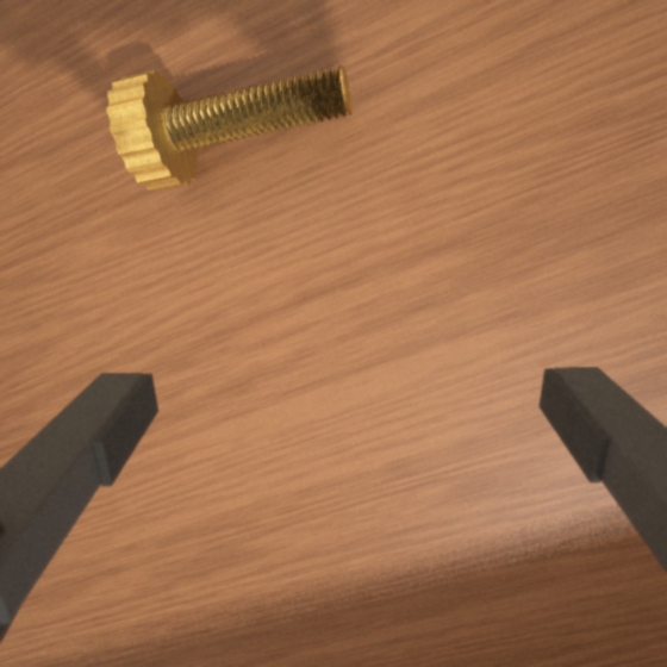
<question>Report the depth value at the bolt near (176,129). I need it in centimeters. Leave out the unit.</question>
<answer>22.1</answer>
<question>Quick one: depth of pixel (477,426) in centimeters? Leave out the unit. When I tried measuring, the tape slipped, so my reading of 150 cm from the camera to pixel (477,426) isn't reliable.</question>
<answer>24.6</answer>
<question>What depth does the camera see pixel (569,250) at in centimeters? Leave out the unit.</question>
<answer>22.9</answer>
